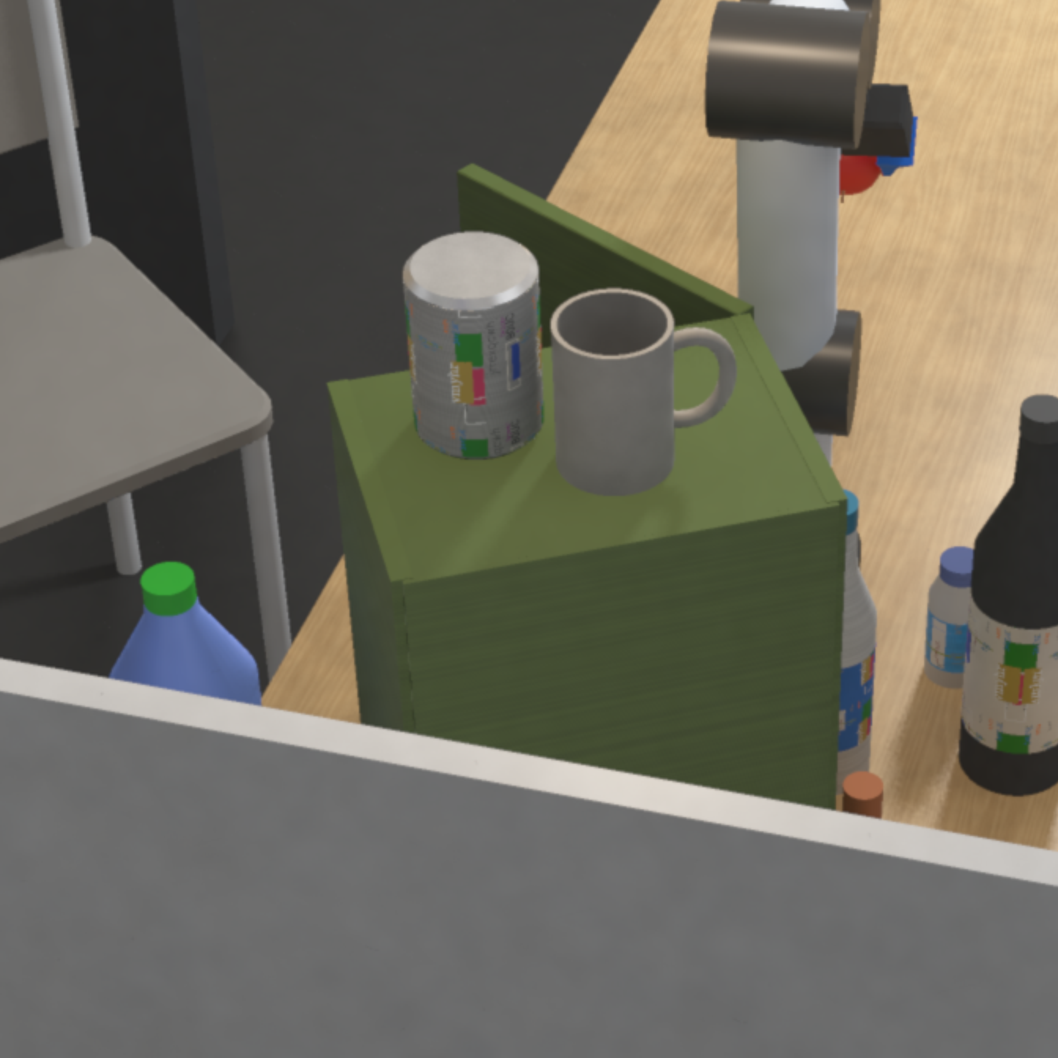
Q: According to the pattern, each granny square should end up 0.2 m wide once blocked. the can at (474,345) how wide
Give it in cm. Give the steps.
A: Depth: about 161.1 cm
Endpoints: (408, 349), (540, 342)
Size in the image = sqrt((540 - 408)^2 + (349 - 342)^2) = 132 px
Focal length: about 2920 px
Physical size = depth * size in the image / focal length = 161.1 * 132 / 2920 = 7.3 cm
